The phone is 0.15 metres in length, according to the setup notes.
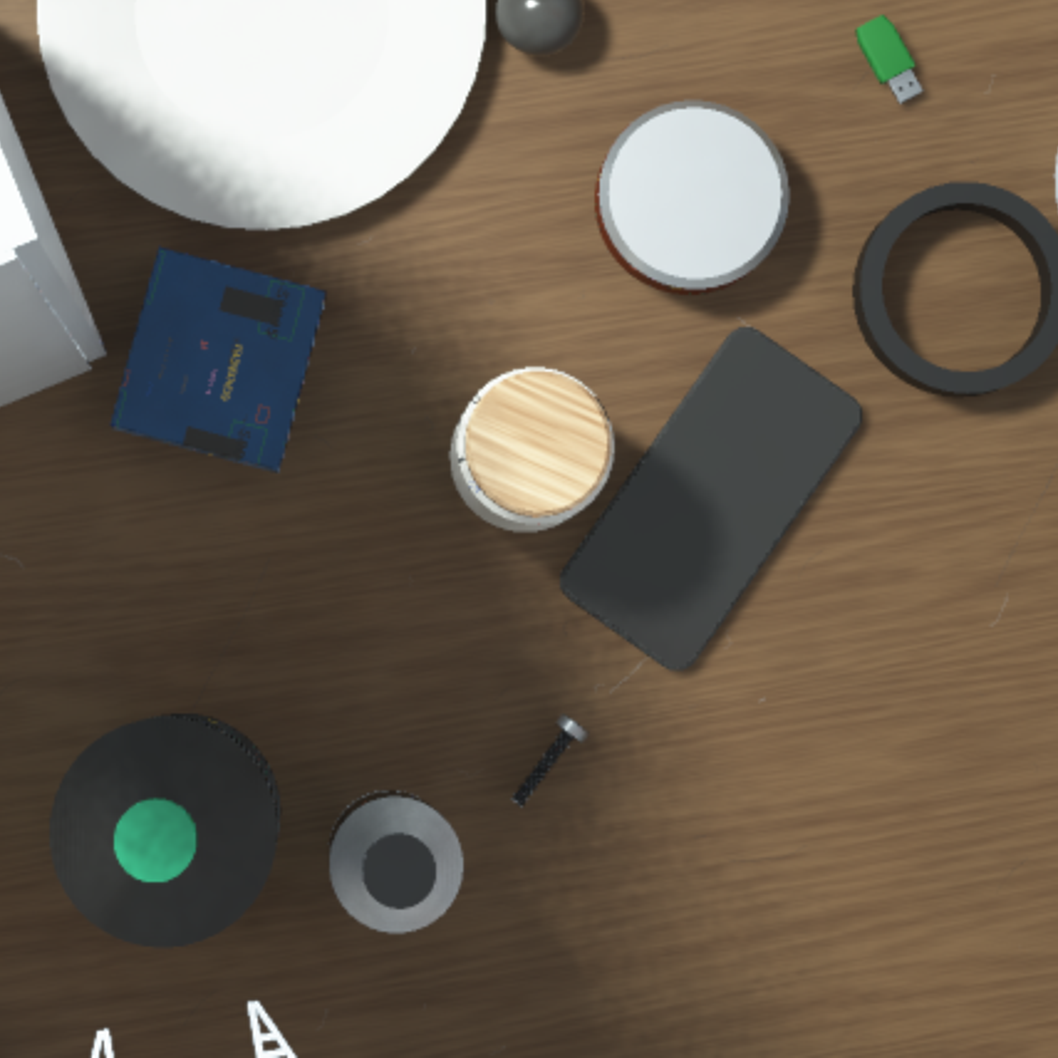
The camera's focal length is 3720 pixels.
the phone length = 0.15 metres
